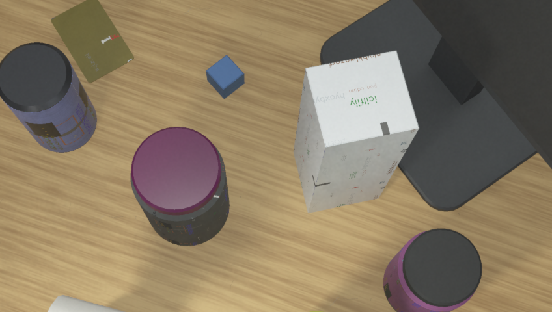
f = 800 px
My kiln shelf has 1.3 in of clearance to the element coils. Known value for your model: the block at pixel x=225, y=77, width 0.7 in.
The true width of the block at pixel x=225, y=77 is 0.7 in.
